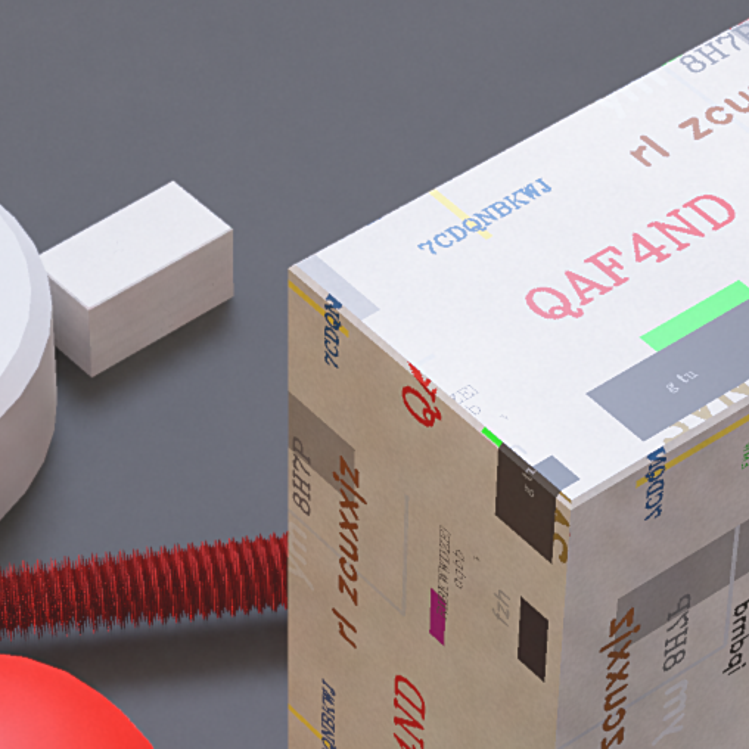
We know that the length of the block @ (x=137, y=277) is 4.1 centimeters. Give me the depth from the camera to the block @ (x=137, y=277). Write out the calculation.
True span = 4.1 cm (your figure)
Edges: (54, 322), (225, 224)
Apparent span = √((225 - 54)² + (322 - 224)²) = 197 px
Focal length ≈ 4190 px
Depth = focal length · true span / apparent span = 4190 · 4.1 / 197 = 87.2 cm
